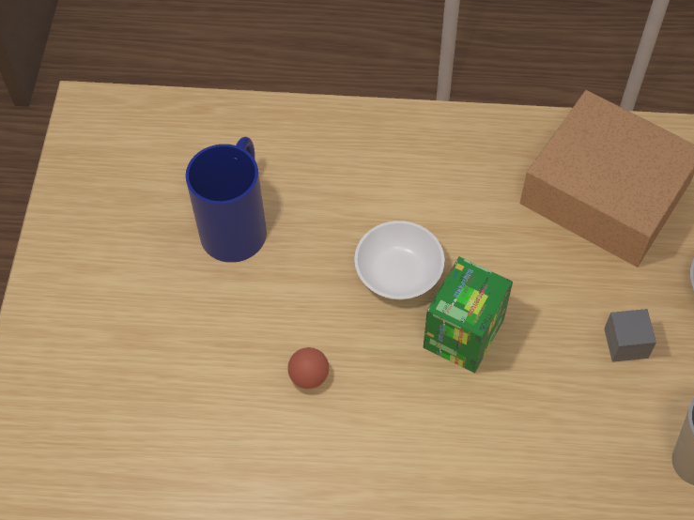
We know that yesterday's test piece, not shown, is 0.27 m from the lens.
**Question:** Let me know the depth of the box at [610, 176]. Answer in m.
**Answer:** about 1.15 m

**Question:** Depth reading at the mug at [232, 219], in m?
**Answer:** about 1.11 m

